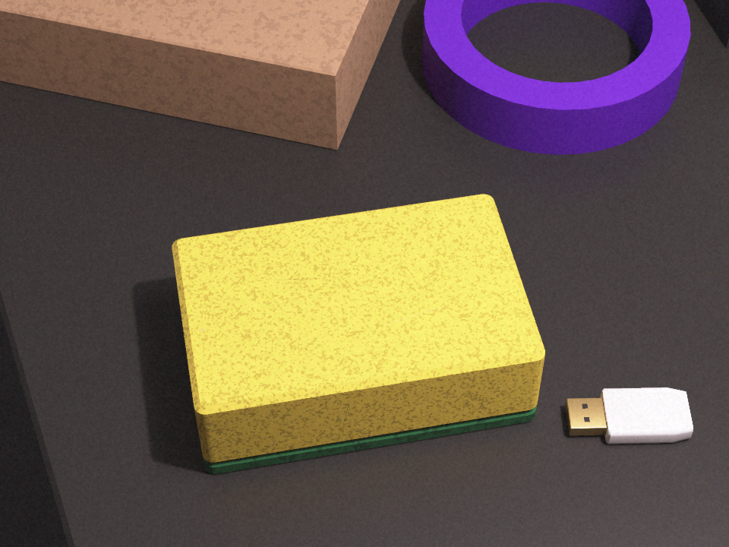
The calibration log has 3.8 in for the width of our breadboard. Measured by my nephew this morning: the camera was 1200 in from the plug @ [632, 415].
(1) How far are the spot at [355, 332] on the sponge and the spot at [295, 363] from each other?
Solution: roughly 0.9 in
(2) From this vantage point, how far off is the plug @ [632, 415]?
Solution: 1200 in can't be right. It looks like about 18.1 in.
